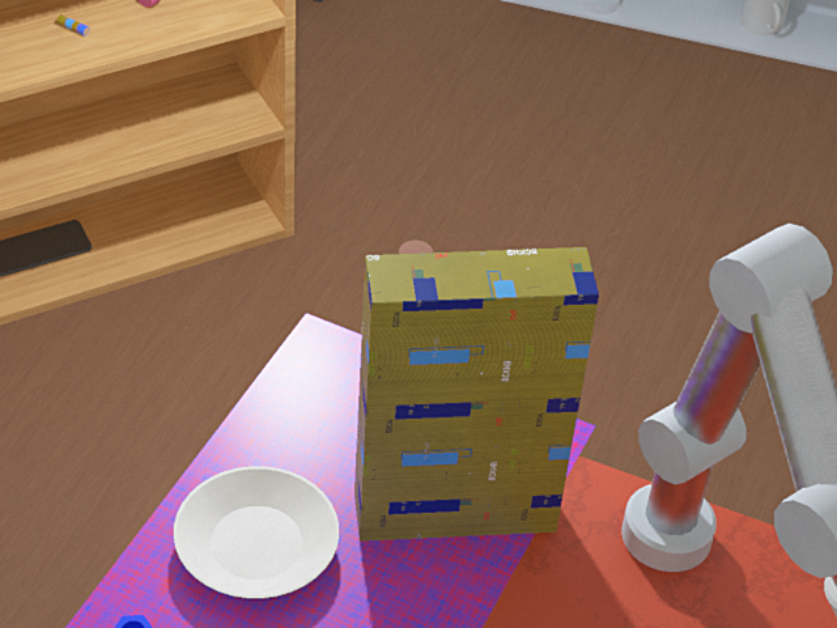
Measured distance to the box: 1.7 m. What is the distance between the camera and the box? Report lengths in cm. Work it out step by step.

Distance ≈ 170.0 cm (from the question)
So the depth is 170.0 cm.
